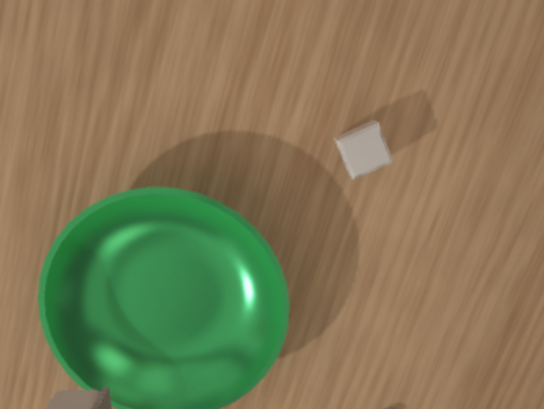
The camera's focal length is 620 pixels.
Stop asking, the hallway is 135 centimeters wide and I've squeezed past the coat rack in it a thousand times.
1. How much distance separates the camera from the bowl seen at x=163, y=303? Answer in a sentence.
The camera depth at the bowl seen at x=163, y=303 is 30 centimeters.
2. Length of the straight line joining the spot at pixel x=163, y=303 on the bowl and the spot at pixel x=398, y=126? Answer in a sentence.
Going straight from the spot at pixel x=163, y=303 on the bowl to the spot at pixel x=398, y=126 covers 14 centimeters.
